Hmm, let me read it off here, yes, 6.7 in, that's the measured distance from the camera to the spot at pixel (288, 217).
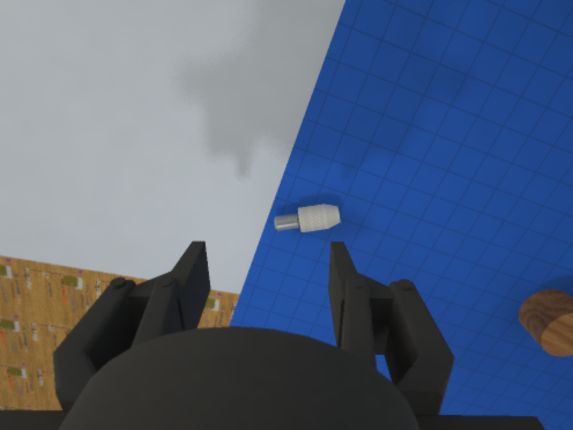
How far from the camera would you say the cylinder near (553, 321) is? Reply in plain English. 7 in.
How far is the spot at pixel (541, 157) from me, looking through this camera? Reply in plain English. 6.5 in.
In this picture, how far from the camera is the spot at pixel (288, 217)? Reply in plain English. 6.7 in.
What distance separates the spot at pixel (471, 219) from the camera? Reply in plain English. The camera is 7 in from the spot at pixel (471, 219).
